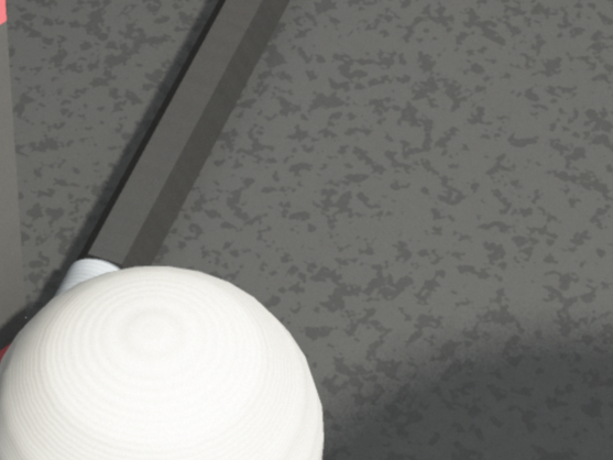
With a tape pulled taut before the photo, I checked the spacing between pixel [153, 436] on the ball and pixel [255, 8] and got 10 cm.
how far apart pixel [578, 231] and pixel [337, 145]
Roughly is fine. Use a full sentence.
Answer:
Between pixel [578, 231] and pixel [337, 145], the distance is 4 cm.
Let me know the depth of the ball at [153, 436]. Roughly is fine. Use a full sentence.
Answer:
The ball at [153, 436] is at a depth of 31 cm.
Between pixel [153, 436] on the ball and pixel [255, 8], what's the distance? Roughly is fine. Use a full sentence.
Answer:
The segment joining pixel [153, 436] on the ball and pixel [255, 8] has a length of 10 cm.
